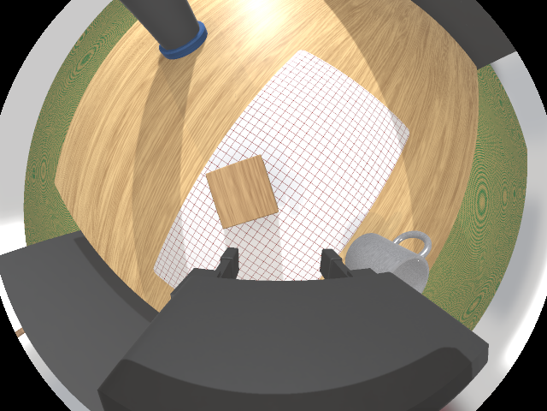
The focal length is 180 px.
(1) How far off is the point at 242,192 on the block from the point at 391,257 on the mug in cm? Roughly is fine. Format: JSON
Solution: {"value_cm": 16}
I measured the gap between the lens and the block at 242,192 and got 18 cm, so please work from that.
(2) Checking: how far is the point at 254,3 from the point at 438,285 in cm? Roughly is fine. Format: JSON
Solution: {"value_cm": 222}
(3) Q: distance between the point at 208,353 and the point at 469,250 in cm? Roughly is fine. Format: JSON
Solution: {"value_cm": 244}
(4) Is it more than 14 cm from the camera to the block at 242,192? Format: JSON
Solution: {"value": true}
